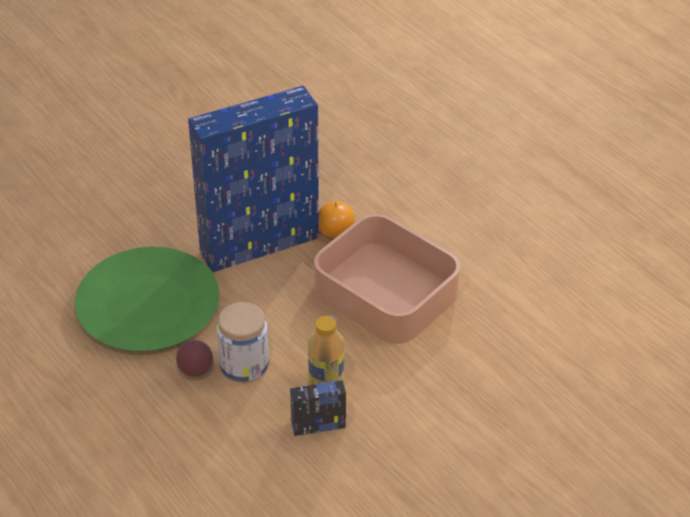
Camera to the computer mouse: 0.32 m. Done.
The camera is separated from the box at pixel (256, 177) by 2.23 m.
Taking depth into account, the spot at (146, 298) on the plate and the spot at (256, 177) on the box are 0.27 m apart.
